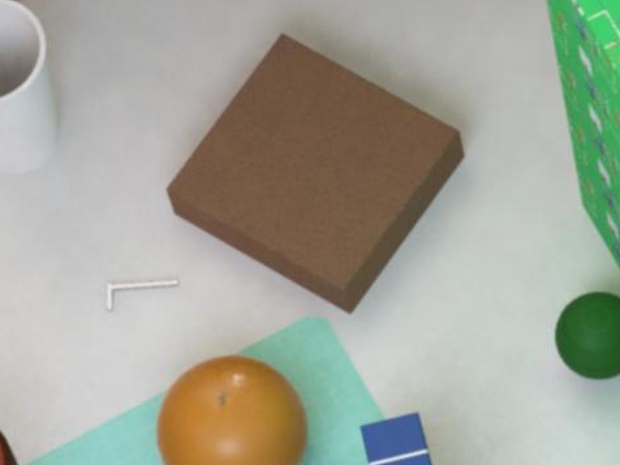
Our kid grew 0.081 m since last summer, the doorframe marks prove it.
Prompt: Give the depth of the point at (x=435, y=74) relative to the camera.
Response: Around 2.68 m.

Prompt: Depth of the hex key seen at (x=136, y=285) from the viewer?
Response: About 2.65 m from the camera.

